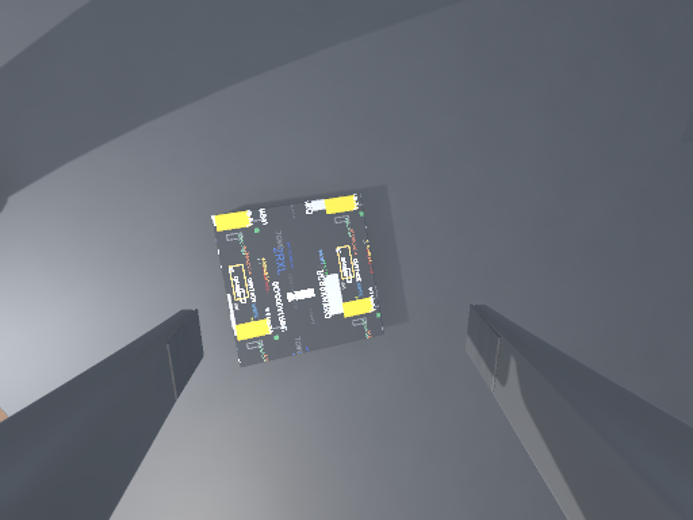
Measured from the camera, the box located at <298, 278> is 0.358 m away.
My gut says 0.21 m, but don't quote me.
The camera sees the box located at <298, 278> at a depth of 0.358 m.
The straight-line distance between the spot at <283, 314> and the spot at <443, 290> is 0.183 m.
